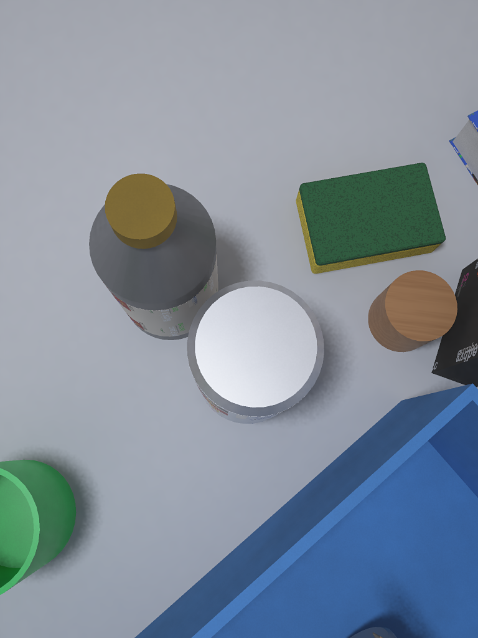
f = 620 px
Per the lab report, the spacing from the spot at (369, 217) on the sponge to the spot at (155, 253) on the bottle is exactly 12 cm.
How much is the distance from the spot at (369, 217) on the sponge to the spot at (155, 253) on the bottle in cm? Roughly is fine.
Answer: 12 cm.
